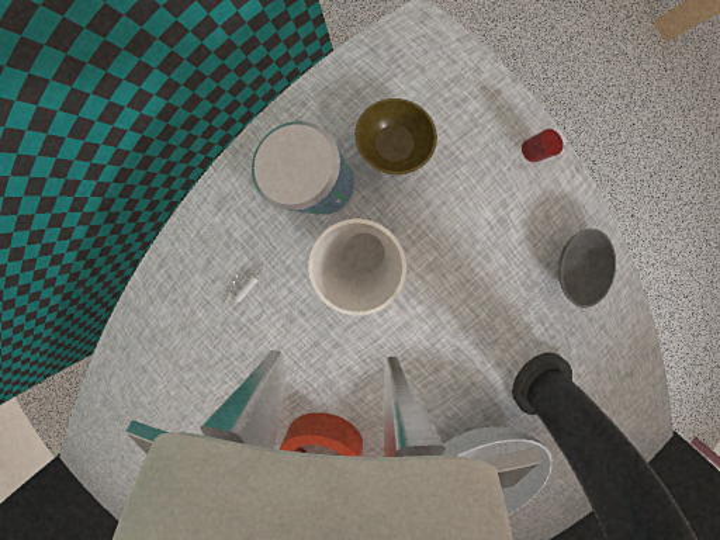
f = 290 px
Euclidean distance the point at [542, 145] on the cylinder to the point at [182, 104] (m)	0.676
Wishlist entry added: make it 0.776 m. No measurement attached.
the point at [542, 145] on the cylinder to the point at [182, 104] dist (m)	0.676
